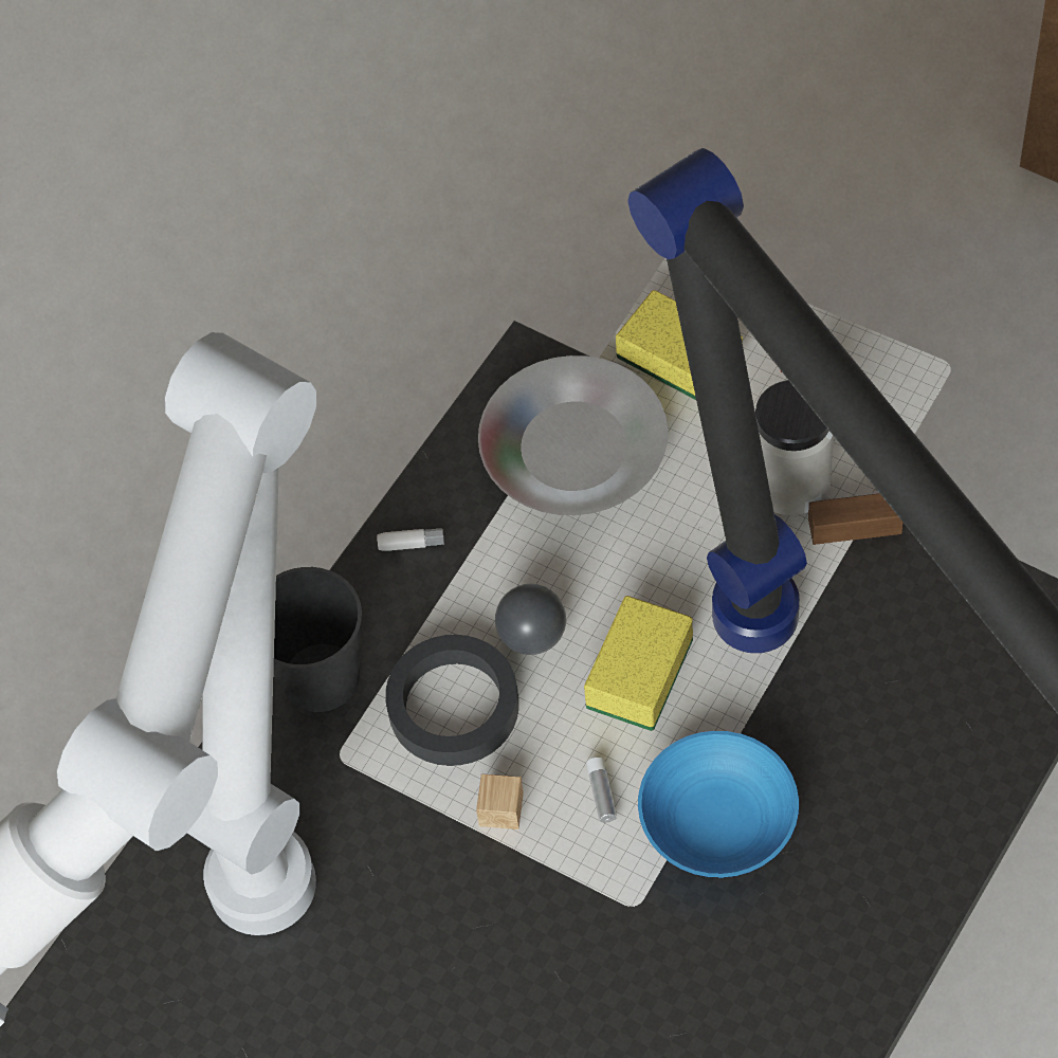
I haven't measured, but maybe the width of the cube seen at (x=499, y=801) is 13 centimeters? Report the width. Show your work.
Depth ~ 201.8 cm
Edge pixels: (478, 799), (520, 803)
Size in pixels = sqrt((520 - 478)**2 + (803 - 799)**2) = 42 px
Focal length ~ 2650 px
True size = depth * size in pixels / focal length = 201.8 * 42 / 2650 = 3.2 cm
